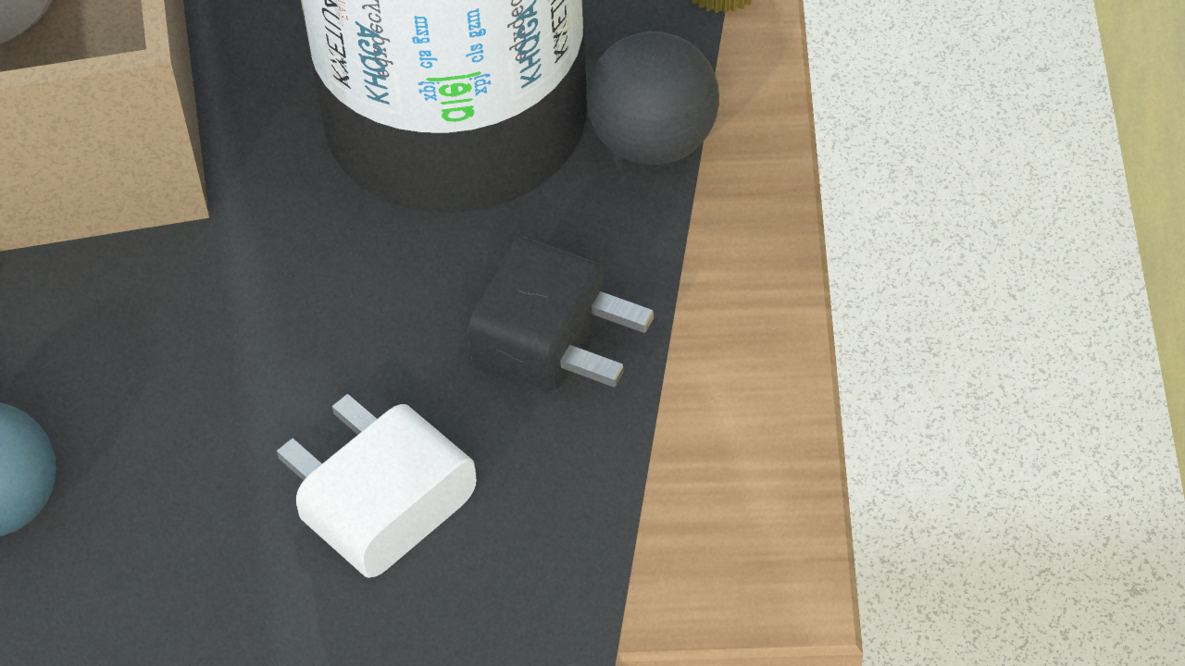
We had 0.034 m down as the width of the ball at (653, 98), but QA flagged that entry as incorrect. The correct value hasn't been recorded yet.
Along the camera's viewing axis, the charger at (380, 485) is 0.736 m out.
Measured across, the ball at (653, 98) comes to 0.042 m.
